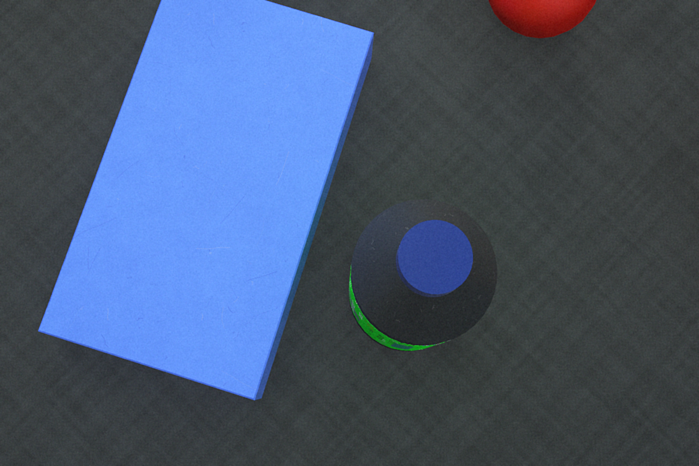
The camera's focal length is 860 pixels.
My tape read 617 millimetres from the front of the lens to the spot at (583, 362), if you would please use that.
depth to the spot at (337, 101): 593 millimetres
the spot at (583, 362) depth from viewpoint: 617 millimetres
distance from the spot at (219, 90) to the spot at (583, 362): 323 millimetres
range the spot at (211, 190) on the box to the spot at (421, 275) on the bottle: 206 millimetres
